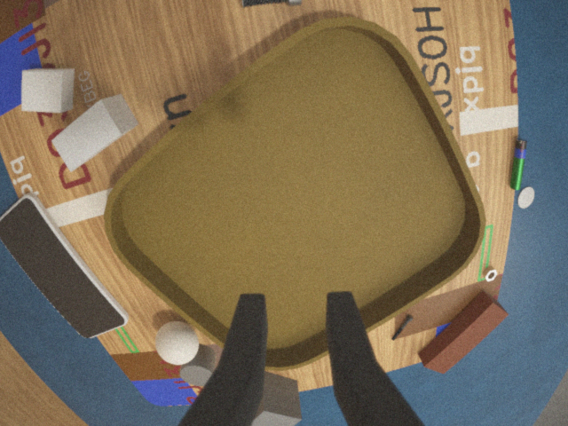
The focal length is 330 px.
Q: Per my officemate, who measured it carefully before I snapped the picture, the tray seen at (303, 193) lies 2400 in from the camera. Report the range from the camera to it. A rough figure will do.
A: It looks closer to 9 in, so I'd double-check that 2400 in.
